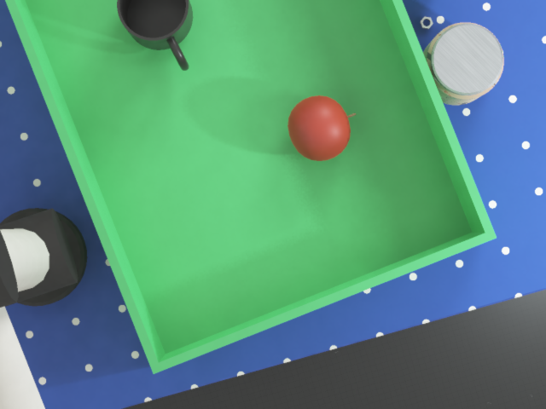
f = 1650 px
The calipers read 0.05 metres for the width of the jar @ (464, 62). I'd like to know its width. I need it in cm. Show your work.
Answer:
Actual size ≈ 5.0 cm (as stated)
So the width is 5.0 cm.
